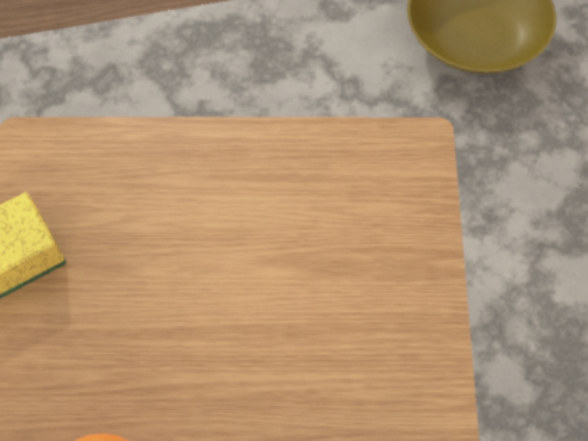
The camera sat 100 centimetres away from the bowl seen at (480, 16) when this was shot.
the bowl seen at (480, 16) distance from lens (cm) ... 100
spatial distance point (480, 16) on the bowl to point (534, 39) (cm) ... 7.4
